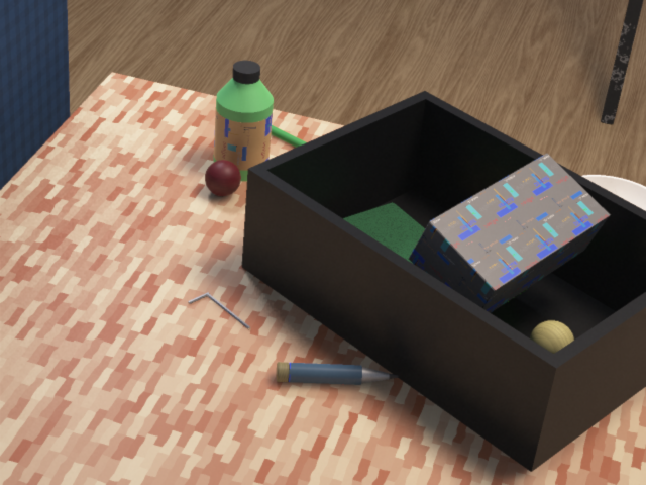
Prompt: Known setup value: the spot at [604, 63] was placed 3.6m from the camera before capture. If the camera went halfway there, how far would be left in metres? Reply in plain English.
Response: That would be 1.8m.

